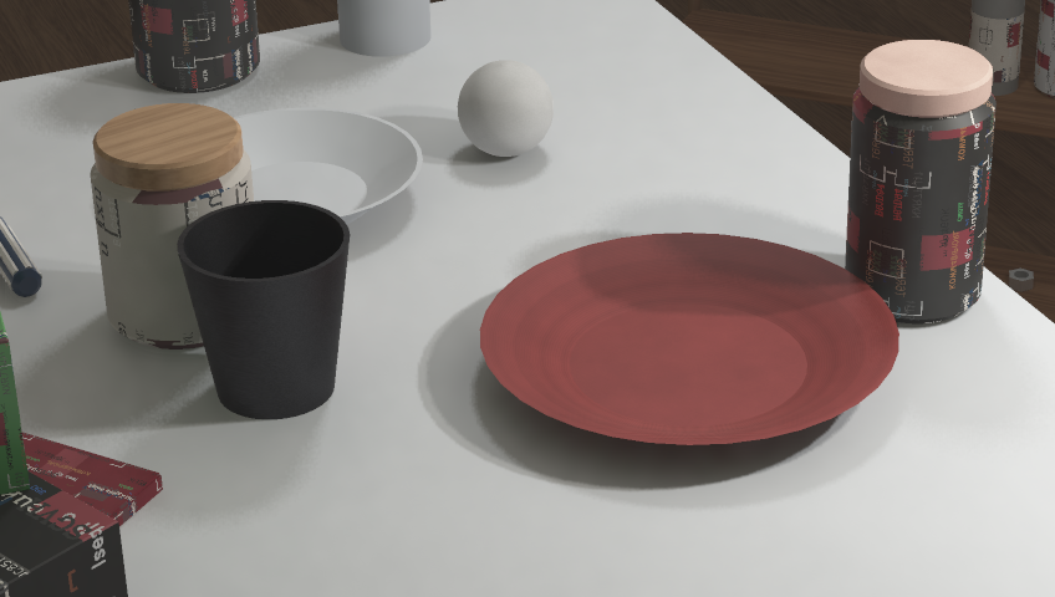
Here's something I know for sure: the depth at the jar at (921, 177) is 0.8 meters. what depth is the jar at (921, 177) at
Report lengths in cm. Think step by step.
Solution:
Distance from the camera = 80.0 cm (your figure)
There's nothing to calculate: the depth is 80.0 cm.
